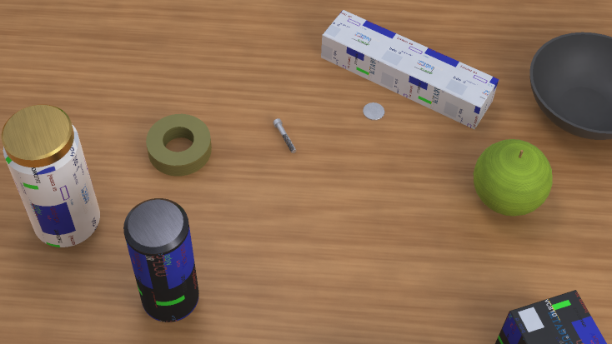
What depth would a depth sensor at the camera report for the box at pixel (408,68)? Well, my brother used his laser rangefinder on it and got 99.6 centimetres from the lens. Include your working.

Distance = 99.6 cm, as given
Answer: 99.6 cm
